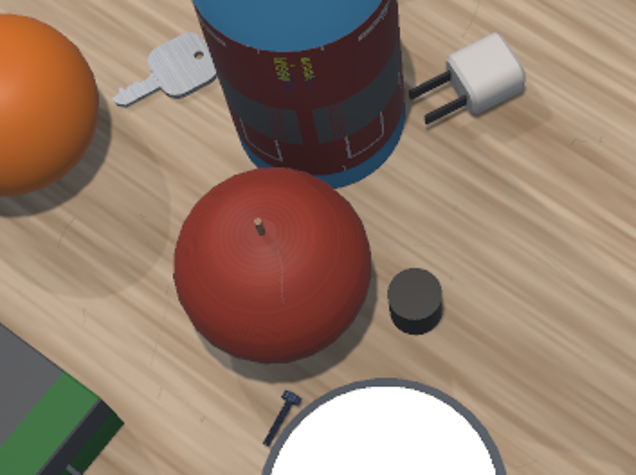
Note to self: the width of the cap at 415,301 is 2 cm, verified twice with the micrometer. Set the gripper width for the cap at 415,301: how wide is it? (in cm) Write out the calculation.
True span = 2.0 cm (as stated)
So the width is 2.0 cm.
